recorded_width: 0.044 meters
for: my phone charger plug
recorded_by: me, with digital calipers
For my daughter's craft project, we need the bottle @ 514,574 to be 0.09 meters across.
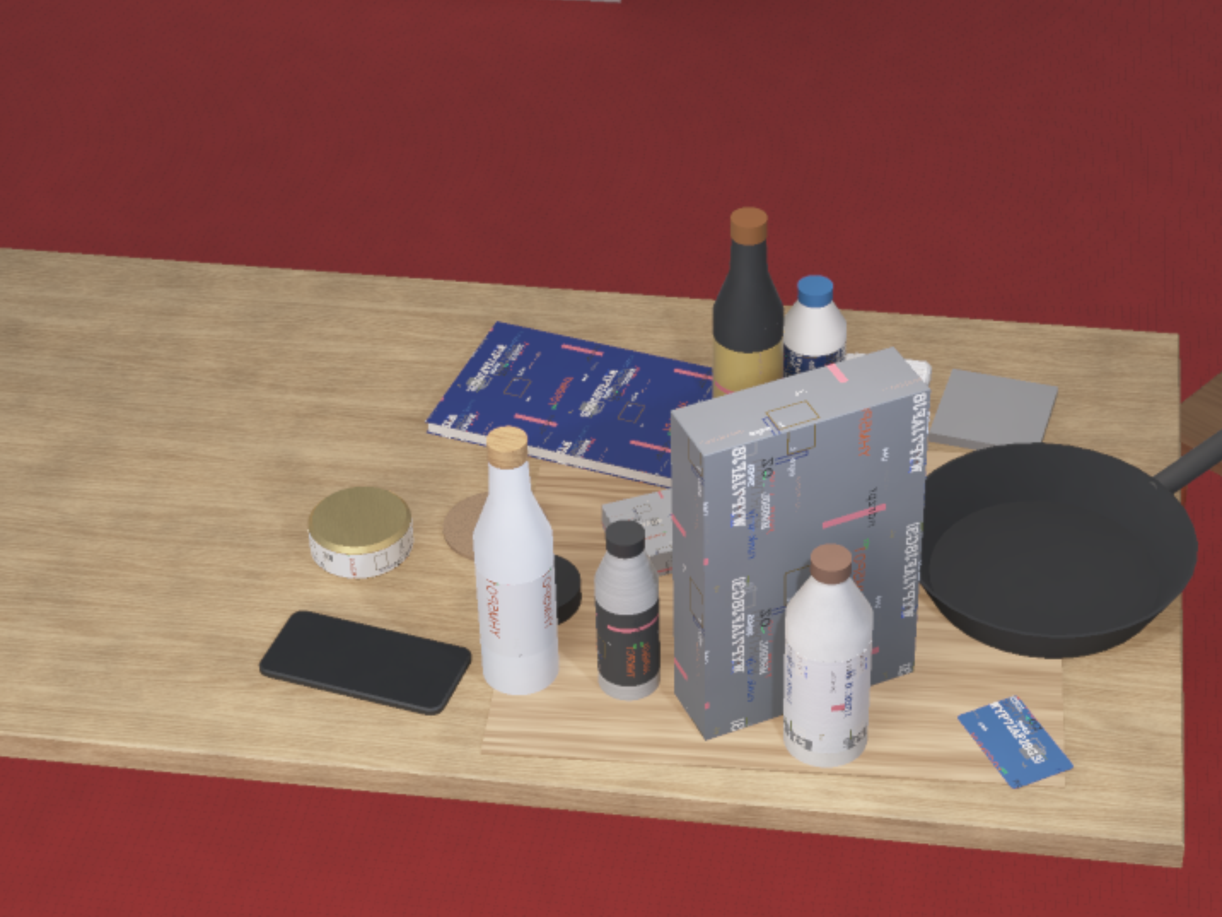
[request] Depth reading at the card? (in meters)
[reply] 2.08 meters.
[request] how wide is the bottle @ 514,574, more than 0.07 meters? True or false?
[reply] False.
